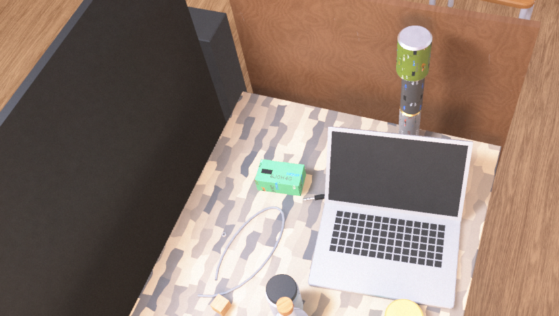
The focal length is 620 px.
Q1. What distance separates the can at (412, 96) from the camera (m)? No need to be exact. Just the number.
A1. 1.5

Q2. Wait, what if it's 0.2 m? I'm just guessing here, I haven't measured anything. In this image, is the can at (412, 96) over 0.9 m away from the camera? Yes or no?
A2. Yes

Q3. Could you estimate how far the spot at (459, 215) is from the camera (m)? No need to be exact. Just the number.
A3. 1.5

